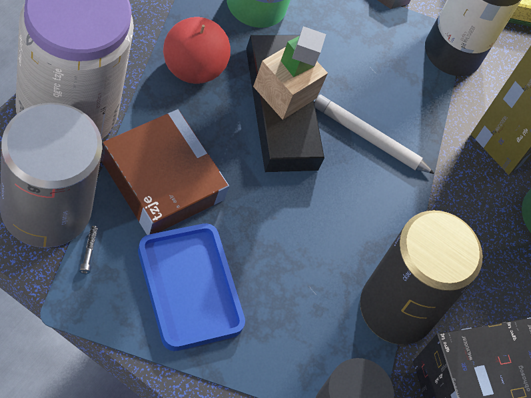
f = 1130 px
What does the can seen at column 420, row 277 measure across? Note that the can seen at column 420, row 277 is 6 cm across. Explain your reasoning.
Actual size ≈ 6.0 cm, as given
No estimate is needed, so the answer is 6.0 cm.
